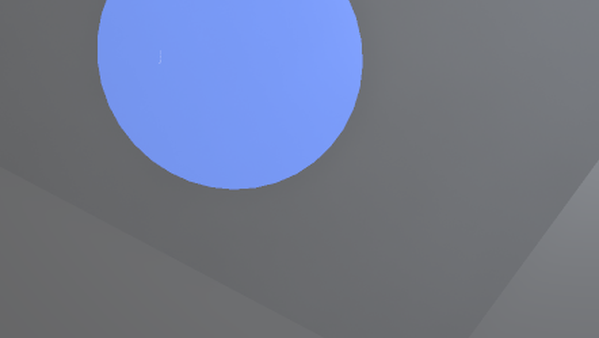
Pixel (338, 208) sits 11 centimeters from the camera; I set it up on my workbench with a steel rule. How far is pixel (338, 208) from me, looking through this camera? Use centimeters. 11
